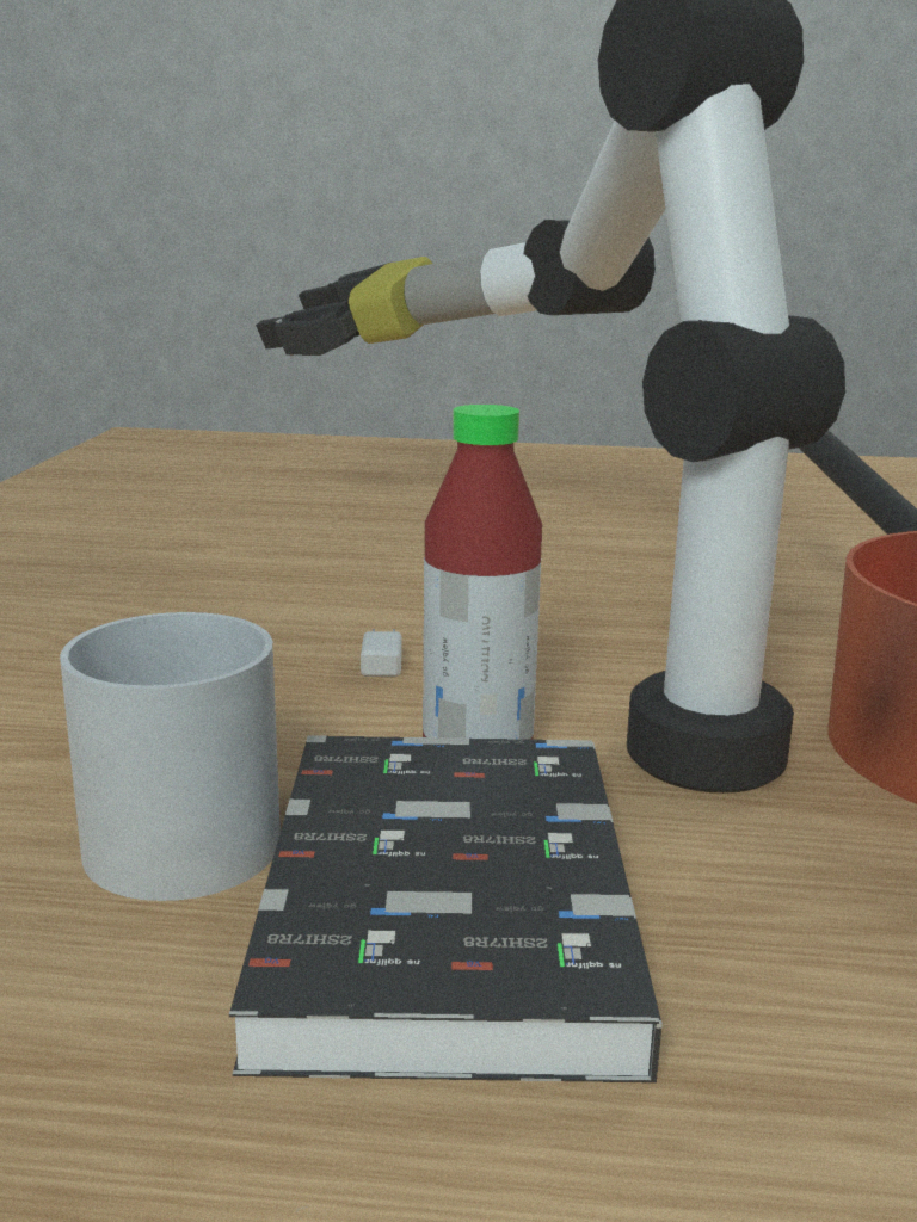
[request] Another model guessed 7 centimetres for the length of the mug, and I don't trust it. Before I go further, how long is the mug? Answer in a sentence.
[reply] I'd say 12.2 centimetres.
